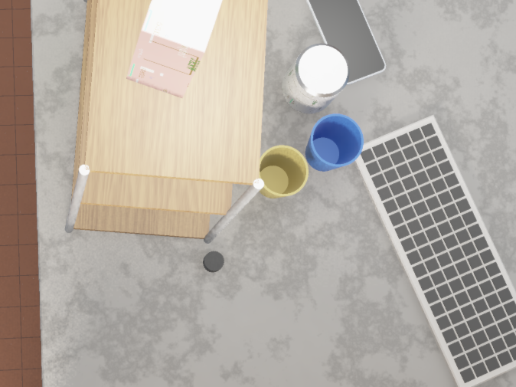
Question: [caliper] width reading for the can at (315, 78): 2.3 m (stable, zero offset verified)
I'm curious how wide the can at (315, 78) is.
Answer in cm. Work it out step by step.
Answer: 2.3 m can't be right, so I'll go by the picture.
Distance from the camera ≈ 204.9 cm
Edges: (295, 60), (335, 96)
Apparent size = √((335 - 295)² + (96 - 60)²) = 54 px
Focal length ≈ 1550 px
Real size = distance from the camera · apparent size / focal length = 204.9 · 54 / 1550 = 7.1 cm
